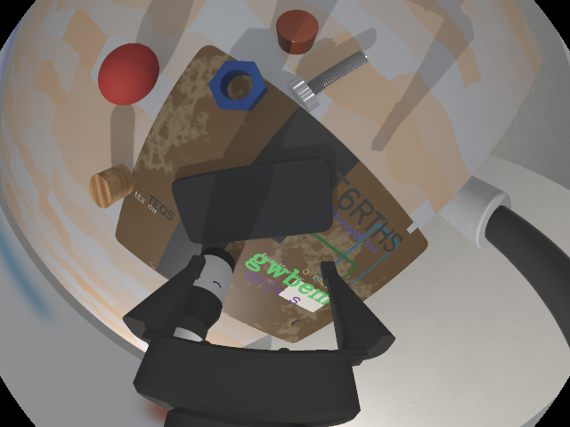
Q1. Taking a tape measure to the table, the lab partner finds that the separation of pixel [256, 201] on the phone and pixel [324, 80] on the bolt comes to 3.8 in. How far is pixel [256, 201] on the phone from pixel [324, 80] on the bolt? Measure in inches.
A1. 3.8 in

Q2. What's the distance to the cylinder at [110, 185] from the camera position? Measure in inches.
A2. 4.7 in

